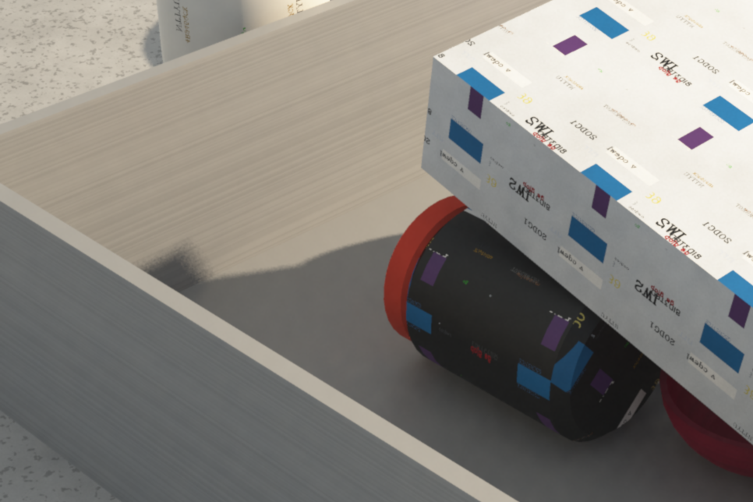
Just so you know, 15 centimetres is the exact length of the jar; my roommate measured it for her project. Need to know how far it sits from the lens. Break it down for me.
Real span = 15.0 cm, as given
Edges: (398, 242), (619, 426)
Apparent span = √((619 − 398)² + (426 − 242)²) = 288 px
Focal length ≈ 1790 px
Distance from the camera = focal length × real span / apparent span = 1790 × 15.0 / 288 = 93.2 cm
